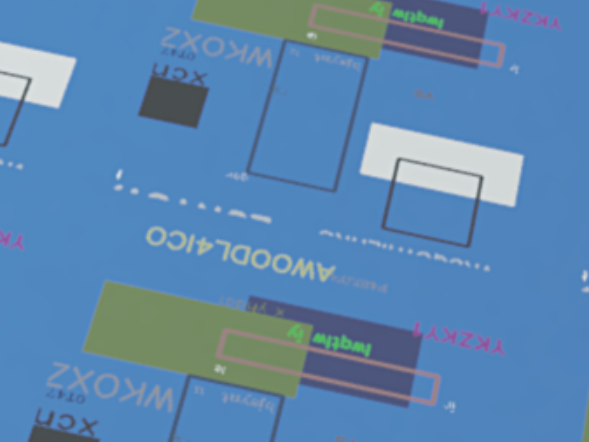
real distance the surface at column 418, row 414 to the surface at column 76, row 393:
6.2 centimeters
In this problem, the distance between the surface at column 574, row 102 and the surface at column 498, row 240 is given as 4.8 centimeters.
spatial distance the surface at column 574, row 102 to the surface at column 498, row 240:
4.8 centimeters
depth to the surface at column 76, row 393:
48.6 centimeters
